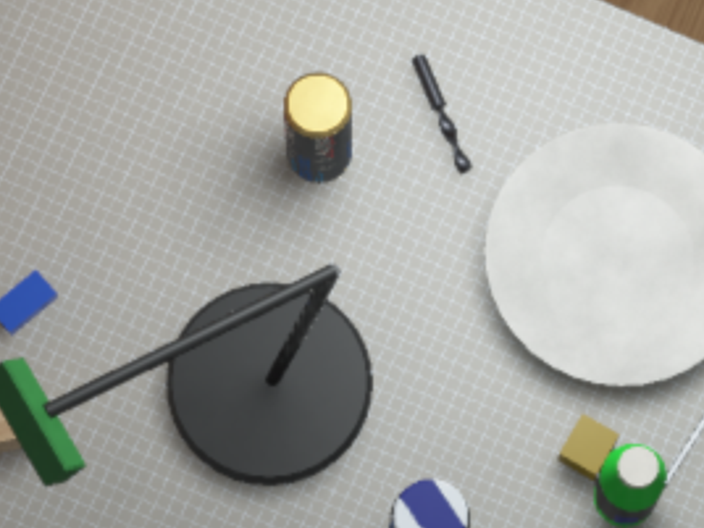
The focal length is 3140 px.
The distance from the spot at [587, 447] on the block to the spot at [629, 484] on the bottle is 0.3 ft.
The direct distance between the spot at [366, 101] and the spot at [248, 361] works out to 0.8 ft.
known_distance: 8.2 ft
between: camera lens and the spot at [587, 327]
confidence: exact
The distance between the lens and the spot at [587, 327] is 8.2 ft.
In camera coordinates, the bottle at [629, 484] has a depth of 7.7 ft.
